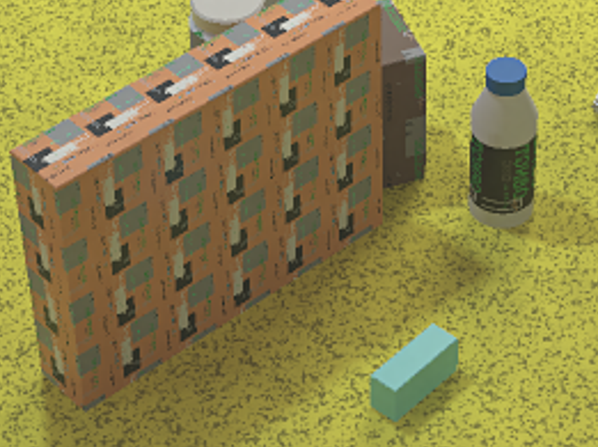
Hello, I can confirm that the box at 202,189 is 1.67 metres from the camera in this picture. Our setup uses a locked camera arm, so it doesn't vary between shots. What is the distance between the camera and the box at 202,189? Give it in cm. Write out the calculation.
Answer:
Distance from the camera = 167.0 cm (as stated)
Answer: 167.0 cm
